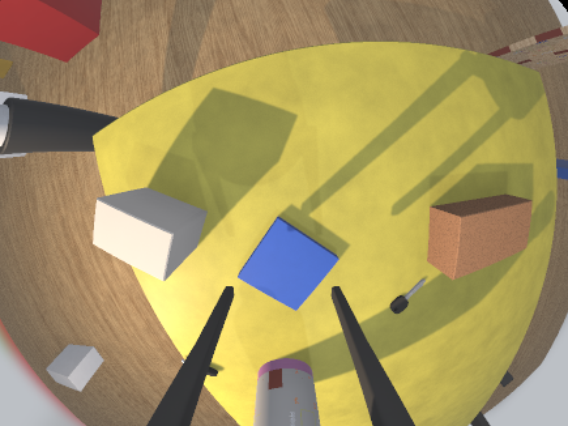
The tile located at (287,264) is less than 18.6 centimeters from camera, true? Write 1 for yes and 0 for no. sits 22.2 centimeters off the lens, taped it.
0

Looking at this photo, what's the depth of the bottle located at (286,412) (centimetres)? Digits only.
17.6

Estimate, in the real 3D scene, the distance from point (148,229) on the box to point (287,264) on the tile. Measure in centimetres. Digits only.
13.7

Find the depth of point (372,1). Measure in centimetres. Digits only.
82.1

